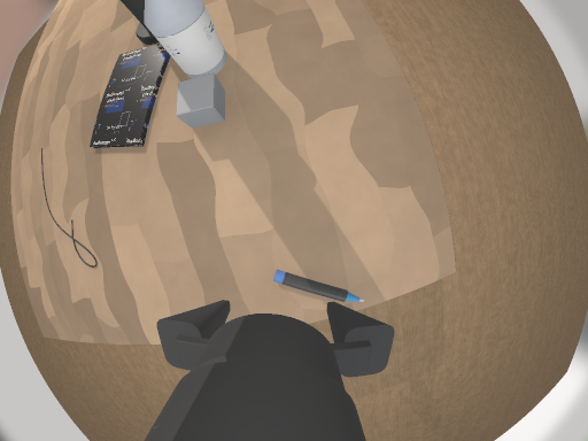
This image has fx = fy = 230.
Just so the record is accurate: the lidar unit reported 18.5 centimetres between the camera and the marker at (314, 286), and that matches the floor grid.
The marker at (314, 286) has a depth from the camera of 18.5 centimetres.
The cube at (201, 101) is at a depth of 15.5 centimetres.
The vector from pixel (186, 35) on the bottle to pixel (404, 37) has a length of 129.8 centimetres.
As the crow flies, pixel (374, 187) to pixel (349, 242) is 5.3 centimetres.
